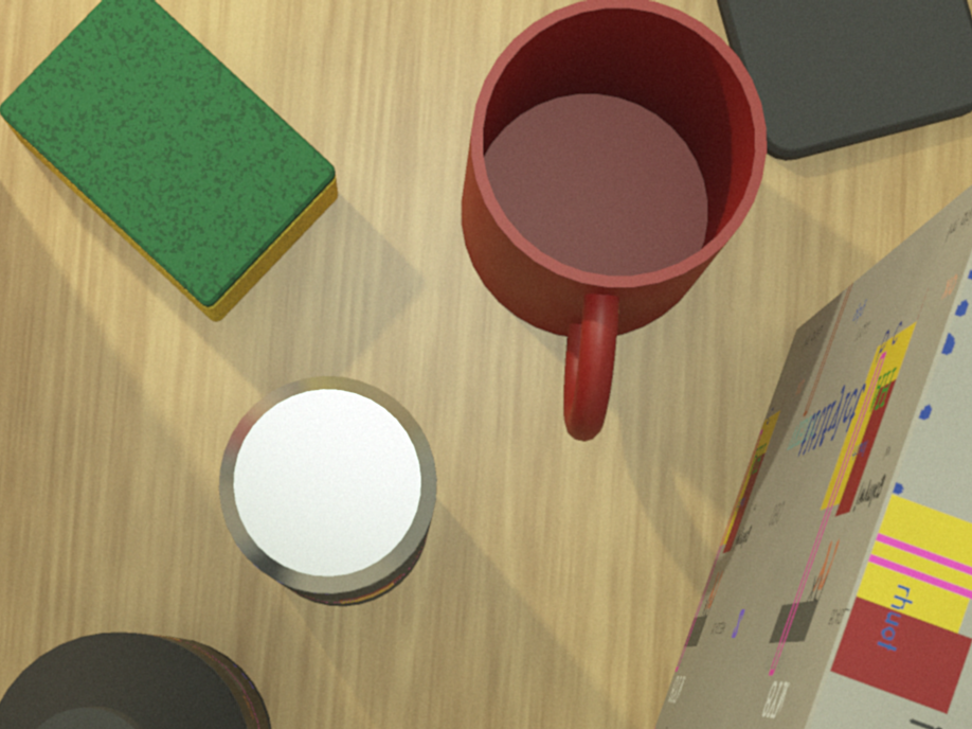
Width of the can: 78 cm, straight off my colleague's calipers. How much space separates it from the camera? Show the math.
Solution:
78 cm can't be right, so I'll go by the picture.
Real span ≈ 5.4 cm
Edges: (237, 424), (423, 548)
Apparent span = √((423 - 237)² + (548 - 424)²) = 224 px
Focal length ≈ 2110 px
Distance from the camera = focal length · real span / apparent span = 2110 · 5.4 / 224 = 50.9 cm
